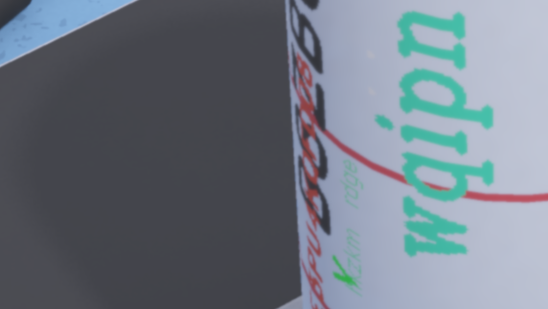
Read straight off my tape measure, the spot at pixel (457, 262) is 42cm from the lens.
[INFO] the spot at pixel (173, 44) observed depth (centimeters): 57.5
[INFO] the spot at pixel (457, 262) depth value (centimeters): 42
